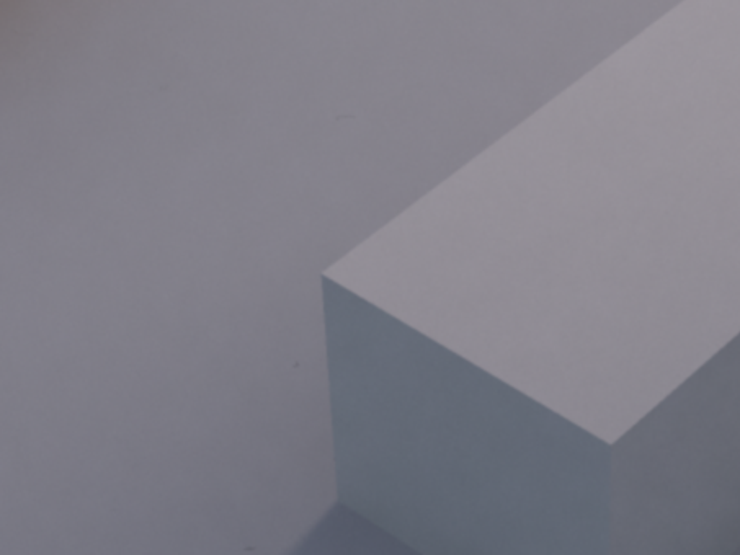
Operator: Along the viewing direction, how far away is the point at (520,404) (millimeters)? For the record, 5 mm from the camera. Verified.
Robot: I think there's been a mix-up: it looks like 349 mm, not 5 mm.
